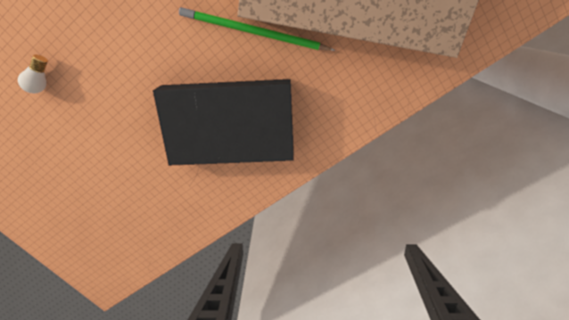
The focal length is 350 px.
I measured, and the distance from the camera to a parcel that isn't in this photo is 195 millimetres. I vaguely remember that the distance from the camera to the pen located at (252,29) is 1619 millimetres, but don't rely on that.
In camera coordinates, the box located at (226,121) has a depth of 319 millimetres.
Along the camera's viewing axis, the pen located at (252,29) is 301 millimetres out.
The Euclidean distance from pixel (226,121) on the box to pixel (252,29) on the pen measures 84 millimetres.
